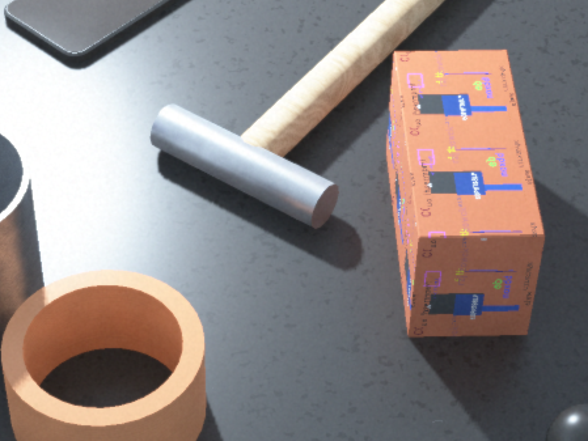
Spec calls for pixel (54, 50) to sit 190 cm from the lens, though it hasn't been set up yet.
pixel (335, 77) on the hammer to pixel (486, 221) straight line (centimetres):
18.5
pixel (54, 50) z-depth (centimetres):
101.5
